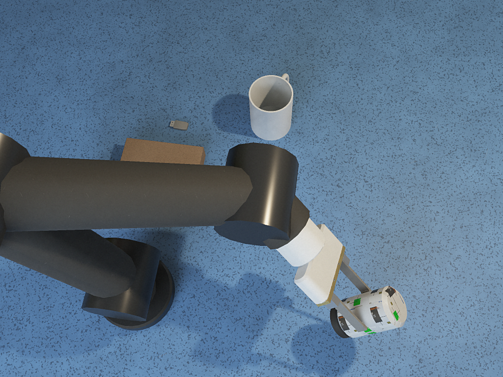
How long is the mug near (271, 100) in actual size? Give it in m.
0.136 metres.

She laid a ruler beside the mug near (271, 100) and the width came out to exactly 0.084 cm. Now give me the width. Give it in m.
That 0.084 cm doesn't fit this picture. I'd estimate 0.084 metres.

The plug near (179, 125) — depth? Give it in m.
1.072 metres.

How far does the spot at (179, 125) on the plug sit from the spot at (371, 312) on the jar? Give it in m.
0.572 metres.

